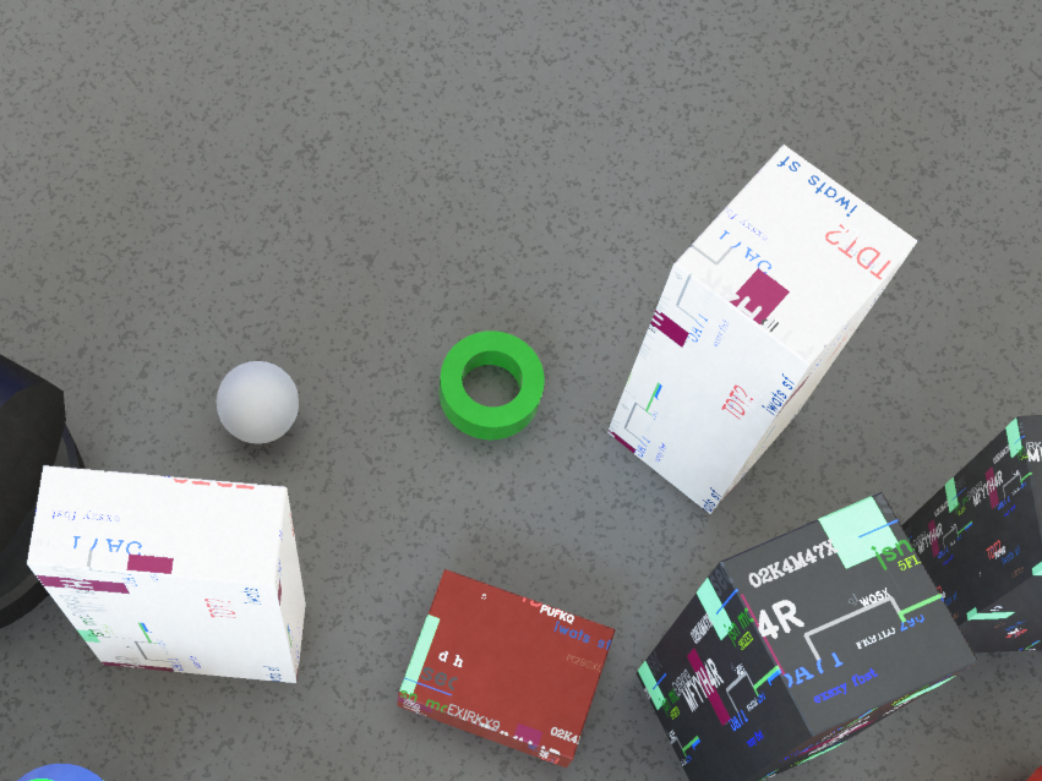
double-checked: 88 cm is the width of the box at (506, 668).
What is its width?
88 cm can't be right. It looks like about 88mm.

